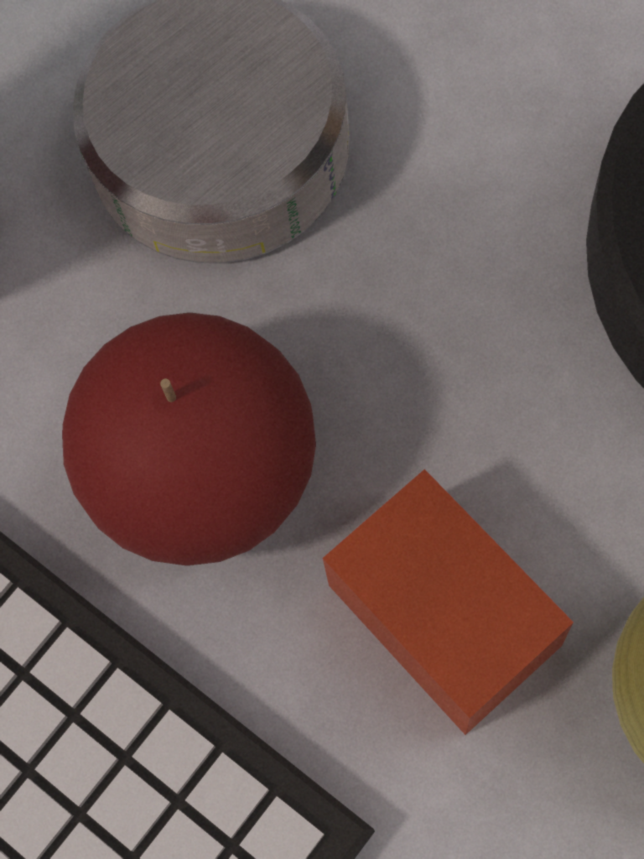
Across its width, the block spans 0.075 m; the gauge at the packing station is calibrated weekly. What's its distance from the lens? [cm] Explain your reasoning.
Real size = 7.5 cm (your figure)
Opposite edges: (370, 517), (522, 681)
Size in the image = sqrt((522 - 370)^2 + (681 - 517)^2) = 224 px
Focal length: about 1450 px
Depth = focal length * real size / size in the image = 1450 * 7.5 / 224 = 48.5 cm
